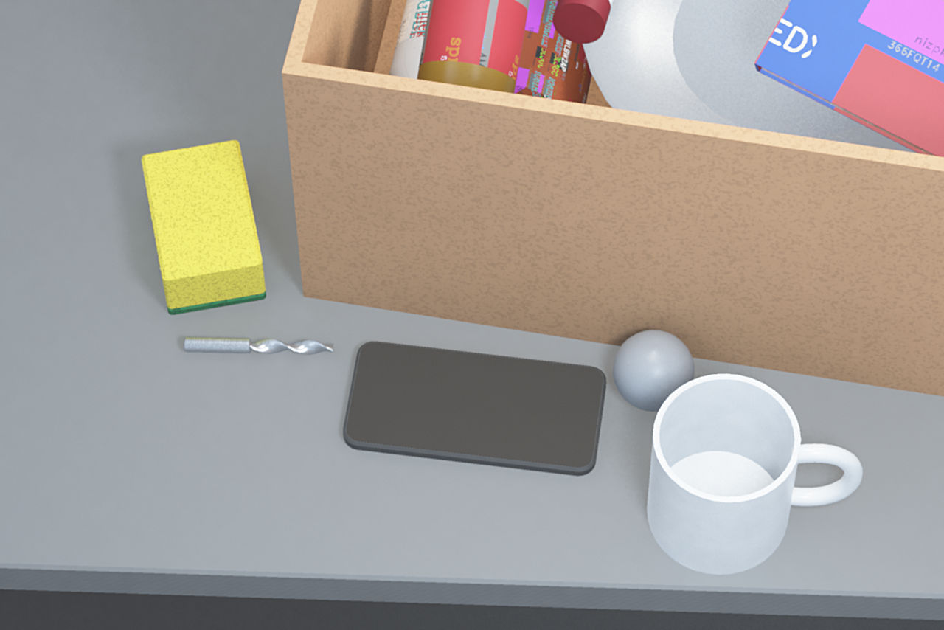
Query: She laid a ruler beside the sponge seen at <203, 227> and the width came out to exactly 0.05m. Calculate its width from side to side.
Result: It's 0.05m.
